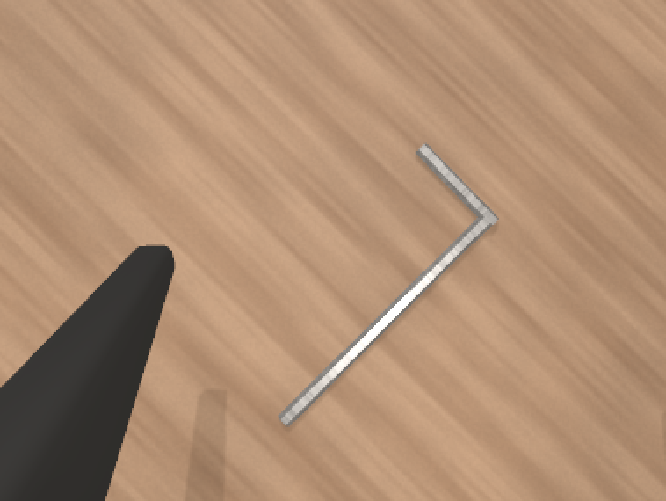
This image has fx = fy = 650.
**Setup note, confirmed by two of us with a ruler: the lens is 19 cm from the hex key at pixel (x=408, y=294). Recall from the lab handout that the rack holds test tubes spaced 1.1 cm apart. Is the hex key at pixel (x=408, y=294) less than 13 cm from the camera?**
no

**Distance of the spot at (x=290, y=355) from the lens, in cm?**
19.4

